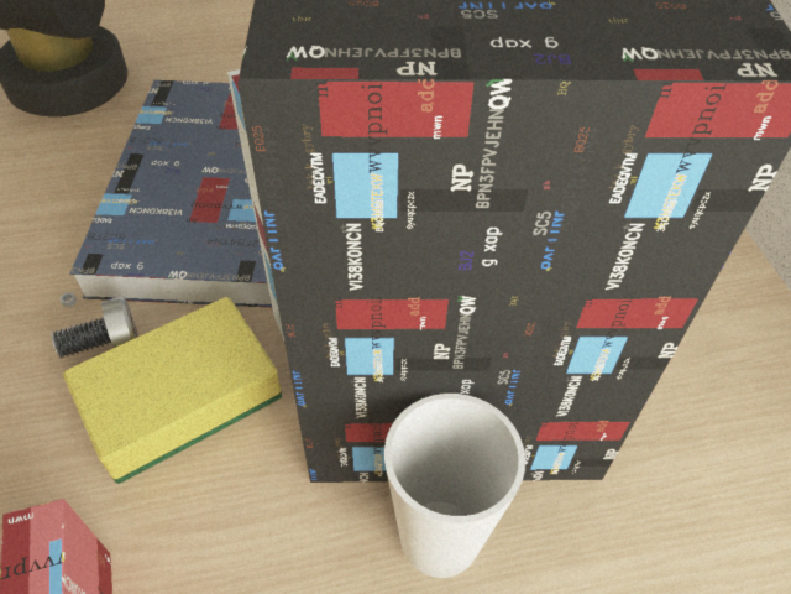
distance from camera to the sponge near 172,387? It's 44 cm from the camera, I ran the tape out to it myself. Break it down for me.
Depth = 44.0 cm, as given
So the depth is 44.0 cm.
